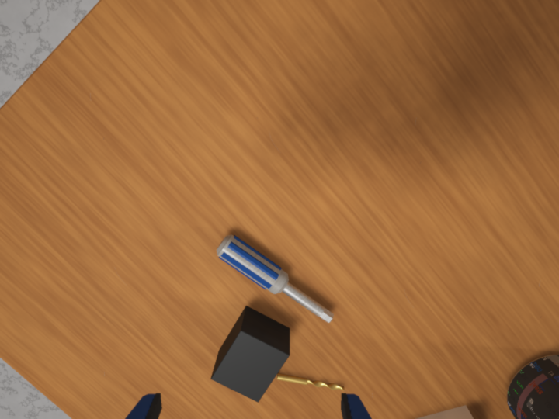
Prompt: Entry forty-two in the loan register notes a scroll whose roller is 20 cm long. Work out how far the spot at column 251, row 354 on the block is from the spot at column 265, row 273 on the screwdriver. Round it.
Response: 6 cm

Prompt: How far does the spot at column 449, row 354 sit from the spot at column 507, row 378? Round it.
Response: 6 cm

